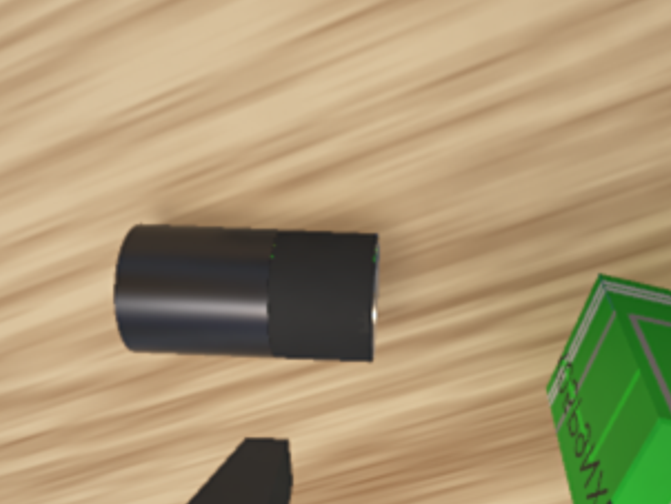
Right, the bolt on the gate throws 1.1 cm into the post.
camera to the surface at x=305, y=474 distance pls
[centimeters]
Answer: 24 cm
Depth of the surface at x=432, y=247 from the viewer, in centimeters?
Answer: 19.5 cm
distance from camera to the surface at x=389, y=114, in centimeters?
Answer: 17.8 cm
